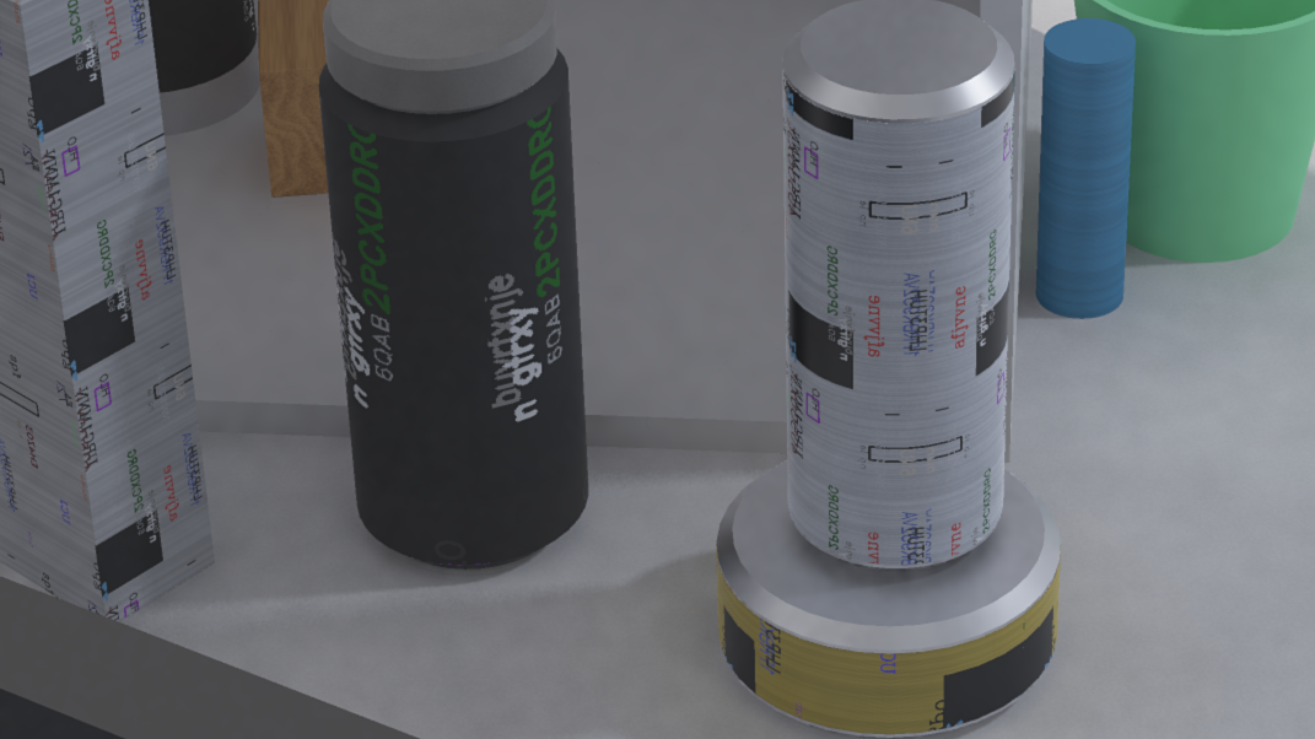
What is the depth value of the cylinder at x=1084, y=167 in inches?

Estimated at 40.9 inches.

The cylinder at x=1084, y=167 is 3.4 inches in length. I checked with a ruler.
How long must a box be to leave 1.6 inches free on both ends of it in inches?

It works out to 6.6 inches.

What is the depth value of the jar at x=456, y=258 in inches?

35.5 inches from the camera.

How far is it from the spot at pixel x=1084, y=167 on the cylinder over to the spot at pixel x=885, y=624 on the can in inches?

It comes to 7.4 inches.

